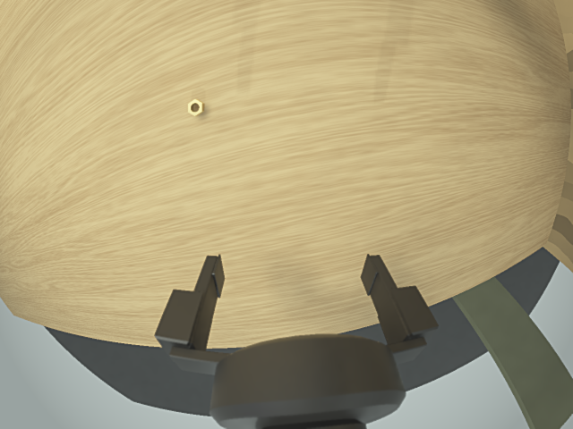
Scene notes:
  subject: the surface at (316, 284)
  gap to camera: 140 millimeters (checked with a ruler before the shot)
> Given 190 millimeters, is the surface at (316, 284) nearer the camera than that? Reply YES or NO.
YES
